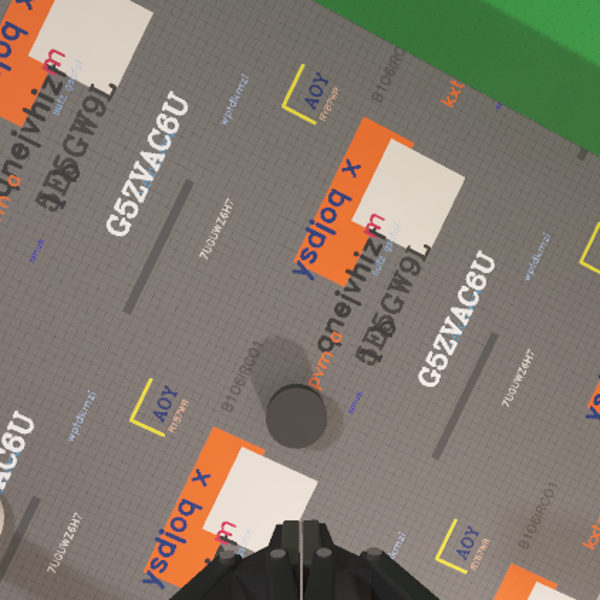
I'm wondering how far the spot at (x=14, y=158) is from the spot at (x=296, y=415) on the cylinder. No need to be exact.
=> approx. 0.36m
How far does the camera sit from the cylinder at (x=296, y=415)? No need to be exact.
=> approx. 0.39m
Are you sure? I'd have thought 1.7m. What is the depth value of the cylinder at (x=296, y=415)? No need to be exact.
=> approx. 0.39m
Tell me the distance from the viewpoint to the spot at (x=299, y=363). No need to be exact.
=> approx. 0.42m
